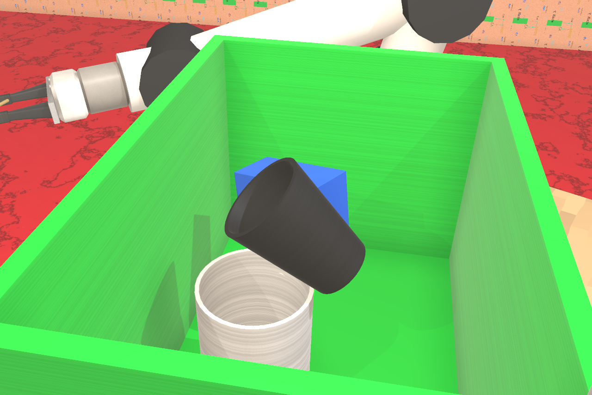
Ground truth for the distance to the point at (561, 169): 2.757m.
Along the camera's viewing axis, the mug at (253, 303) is 0.54m out.
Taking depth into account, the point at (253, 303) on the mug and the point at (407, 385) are 0.165m apart.
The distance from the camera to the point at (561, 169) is 2.757m.
